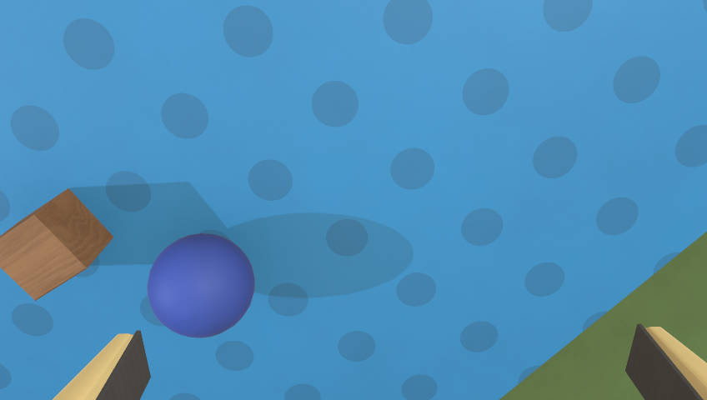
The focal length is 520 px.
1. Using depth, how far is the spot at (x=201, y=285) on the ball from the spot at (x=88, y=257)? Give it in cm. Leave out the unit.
4.8
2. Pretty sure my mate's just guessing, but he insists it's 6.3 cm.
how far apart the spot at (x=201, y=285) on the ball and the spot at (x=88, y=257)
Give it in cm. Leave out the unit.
4.8
